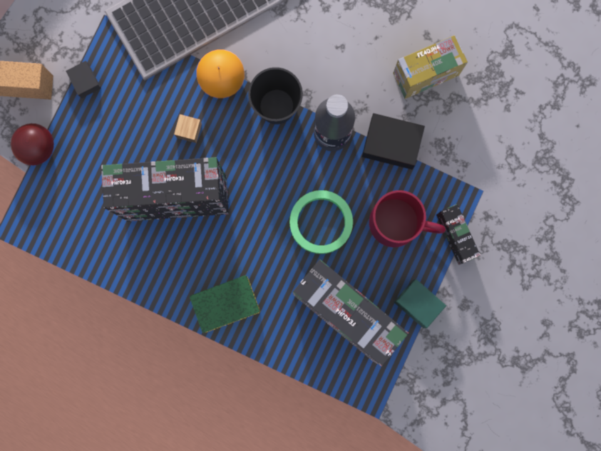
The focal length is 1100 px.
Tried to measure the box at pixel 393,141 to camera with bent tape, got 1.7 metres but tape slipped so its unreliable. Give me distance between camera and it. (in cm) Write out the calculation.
Real size ≈ 8.4 cm
Opposite edges: (367, 134), (419, 148)
Size in pixels = √((419 - 367)² + (148 - 134)²) = 54 px
Depth = focal length · real size / size in pixels = 1100 · 8.4 / 54 = 171.1 cm
